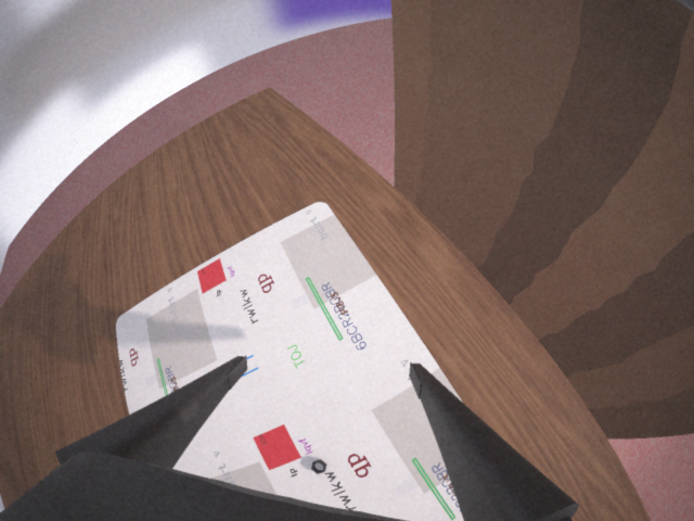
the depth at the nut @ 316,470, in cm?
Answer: 15.4
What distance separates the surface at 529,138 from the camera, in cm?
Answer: 37.9
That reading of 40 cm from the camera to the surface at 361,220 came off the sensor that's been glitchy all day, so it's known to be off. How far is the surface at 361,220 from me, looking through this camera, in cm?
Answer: 26
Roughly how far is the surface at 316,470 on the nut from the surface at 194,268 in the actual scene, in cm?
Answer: 21.7
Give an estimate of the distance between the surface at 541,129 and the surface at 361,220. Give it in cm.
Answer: 37
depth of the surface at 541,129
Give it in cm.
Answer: 34.6
